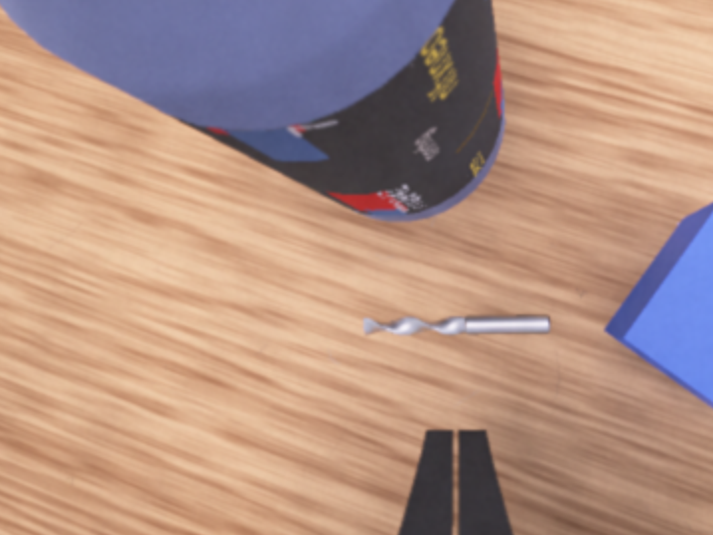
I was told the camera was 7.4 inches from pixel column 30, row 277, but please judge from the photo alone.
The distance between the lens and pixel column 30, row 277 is 9.6 inches.
